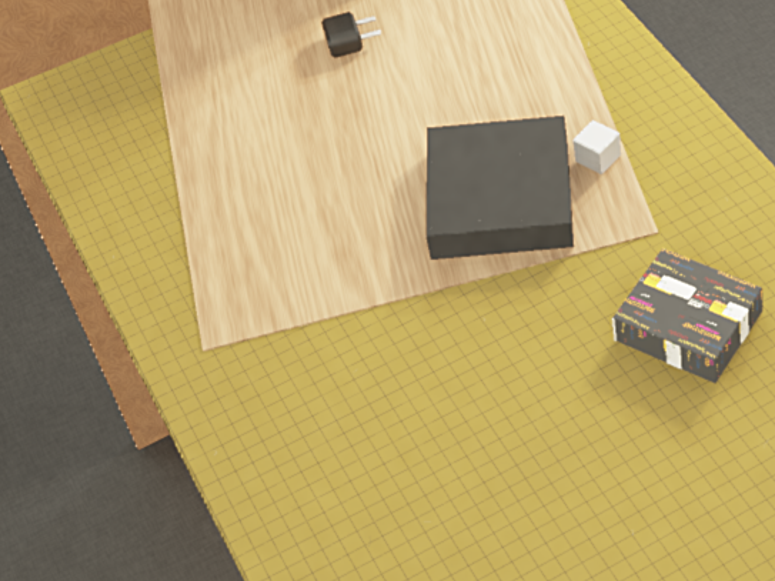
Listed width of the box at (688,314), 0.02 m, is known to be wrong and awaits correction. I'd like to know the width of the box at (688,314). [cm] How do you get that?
Depth: about 128.5 cm
Edges: (632, 290), (744, 337)
Apparent span = sqrt((744 - 632)^2 + (337 - 290)^2) = 121 px
Focal length: about 1780 px
Real span = depth * apparent span / focal length = 128.5 * 121 / 1780 = 8.7 cm
